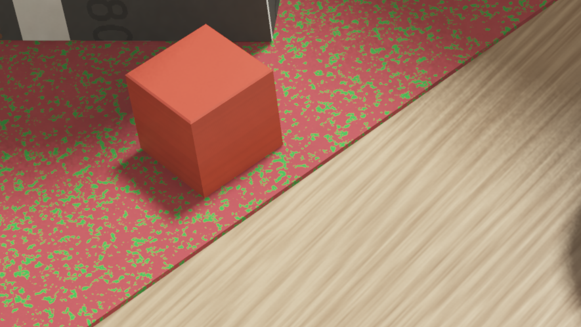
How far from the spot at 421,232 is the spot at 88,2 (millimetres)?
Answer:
127
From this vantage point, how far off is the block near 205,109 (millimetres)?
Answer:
474
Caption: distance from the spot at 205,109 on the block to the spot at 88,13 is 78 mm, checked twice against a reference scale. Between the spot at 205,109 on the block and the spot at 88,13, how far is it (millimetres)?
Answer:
78
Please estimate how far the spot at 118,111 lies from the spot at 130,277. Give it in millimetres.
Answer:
65
